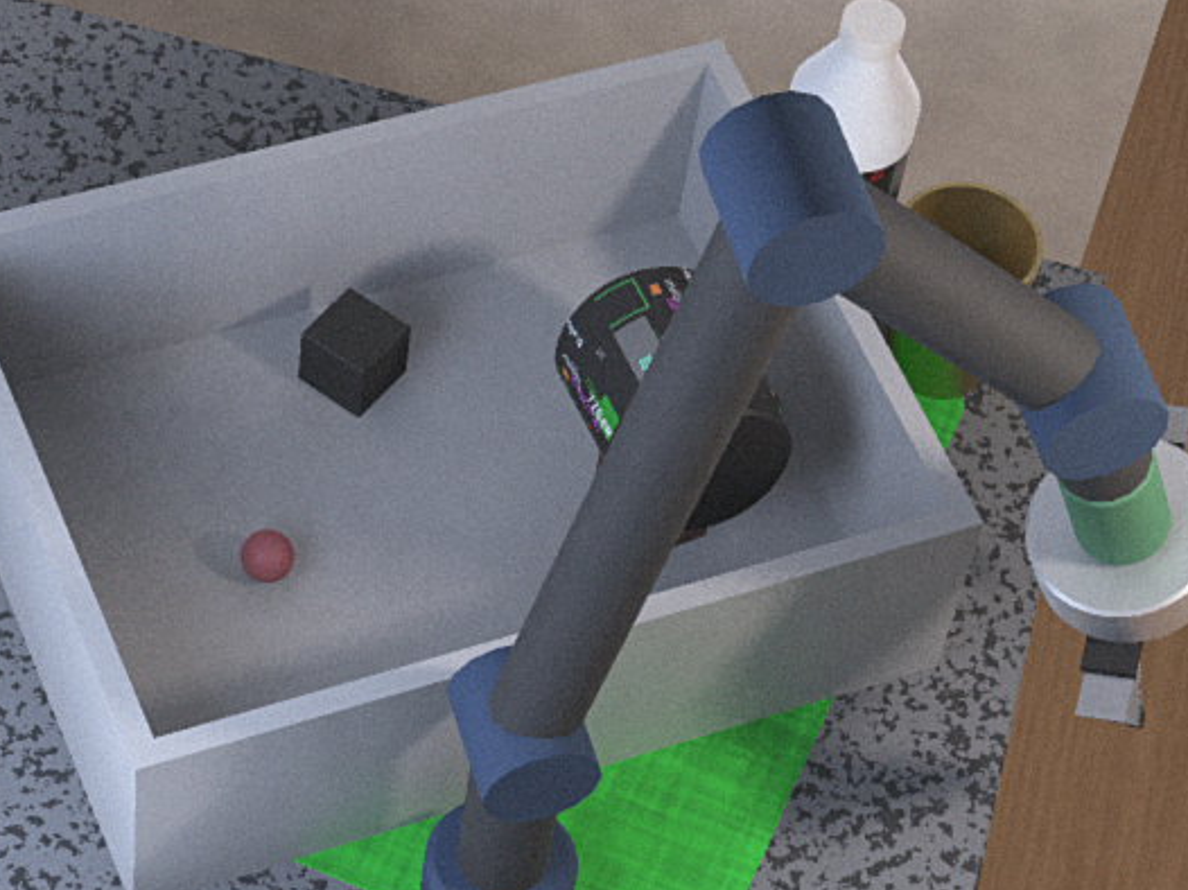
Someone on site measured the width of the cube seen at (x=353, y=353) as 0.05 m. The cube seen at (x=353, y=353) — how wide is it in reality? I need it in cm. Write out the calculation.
Real size = 5.0 cm (from the question)
Answer: 5.0 cm
